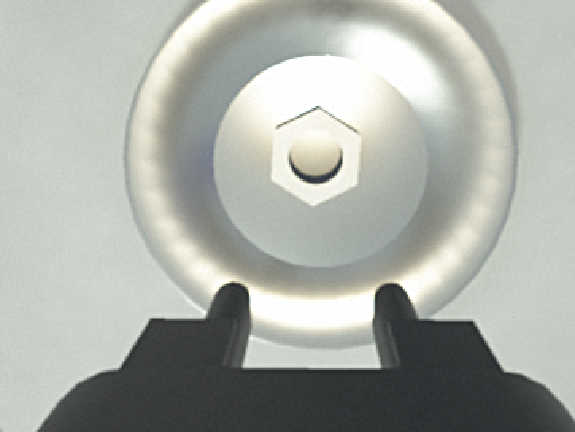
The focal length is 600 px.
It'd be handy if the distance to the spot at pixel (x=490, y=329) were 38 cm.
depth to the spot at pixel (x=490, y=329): 31 cm
